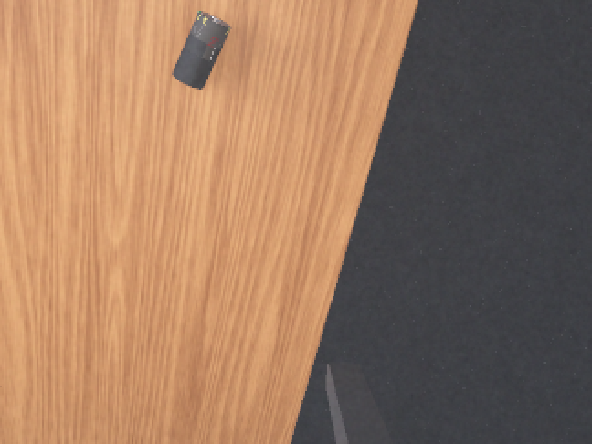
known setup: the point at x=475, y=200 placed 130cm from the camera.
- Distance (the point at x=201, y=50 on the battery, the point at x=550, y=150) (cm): 111.8
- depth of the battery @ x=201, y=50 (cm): 35.9
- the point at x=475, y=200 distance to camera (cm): 130
